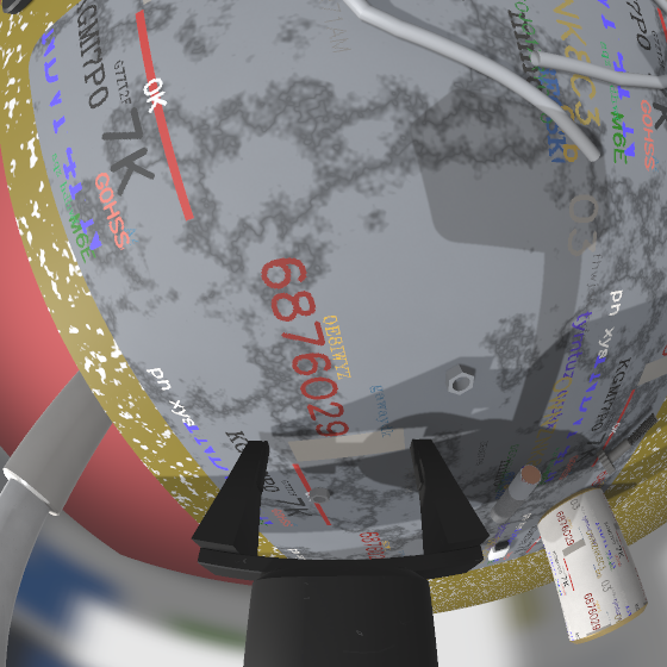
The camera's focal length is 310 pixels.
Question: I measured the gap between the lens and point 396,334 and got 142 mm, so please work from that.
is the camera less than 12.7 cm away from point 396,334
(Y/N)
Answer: N

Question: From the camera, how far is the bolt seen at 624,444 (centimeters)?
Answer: 17.8 cm

